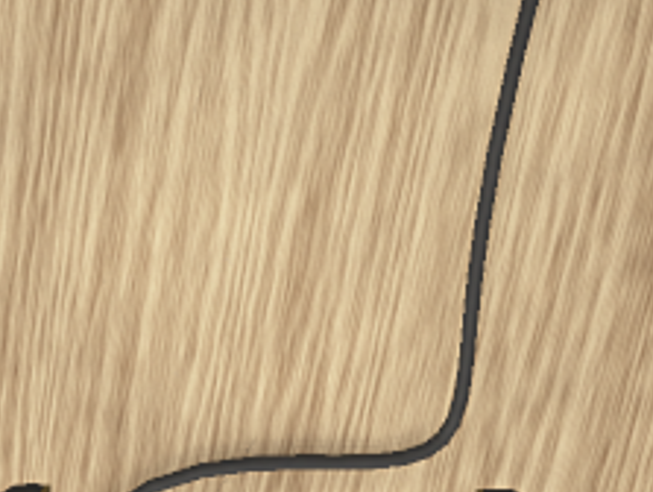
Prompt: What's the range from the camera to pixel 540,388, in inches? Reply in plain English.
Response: About 9.9 inches.

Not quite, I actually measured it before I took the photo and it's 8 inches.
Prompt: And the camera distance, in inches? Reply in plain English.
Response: 8 inches from the camera.

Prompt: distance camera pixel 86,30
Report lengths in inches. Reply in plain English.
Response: That's 7 inches.

